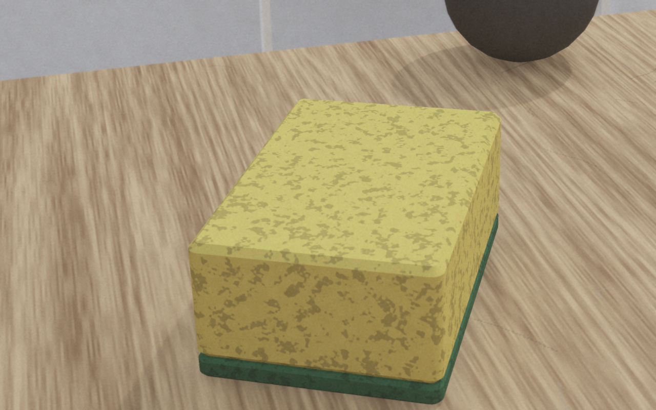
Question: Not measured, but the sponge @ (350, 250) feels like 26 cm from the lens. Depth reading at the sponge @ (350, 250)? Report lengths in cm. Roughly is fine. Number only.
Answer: 32

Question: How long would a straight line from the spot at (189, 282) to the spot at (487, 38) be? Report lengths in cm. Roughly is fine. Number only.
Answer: 20

